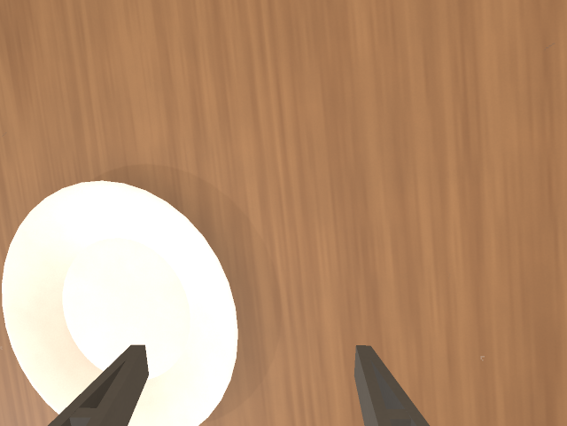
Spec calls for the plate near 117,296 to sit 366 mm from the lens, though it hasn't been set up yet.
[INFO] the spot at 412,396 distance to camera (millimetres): 239
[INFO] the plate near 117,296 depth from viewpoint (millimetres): 280
